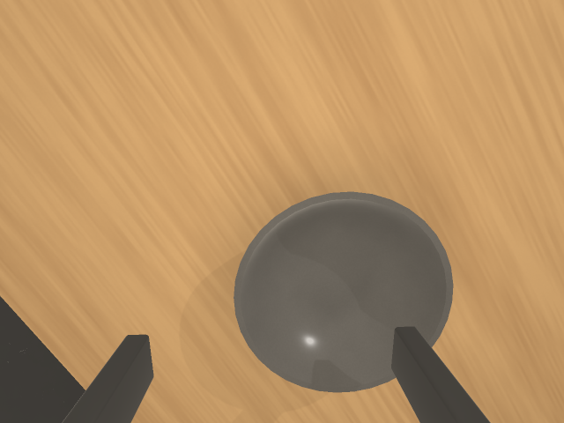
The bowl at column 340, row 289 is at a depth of 16 cm.
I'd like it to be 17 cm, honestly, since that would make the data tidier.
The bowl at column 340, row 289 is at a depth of 16 cm.
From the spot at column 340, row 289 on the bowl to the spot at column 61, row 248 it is 15 cm.
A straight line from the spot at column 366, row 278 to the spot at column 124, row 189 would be 13 cm long.
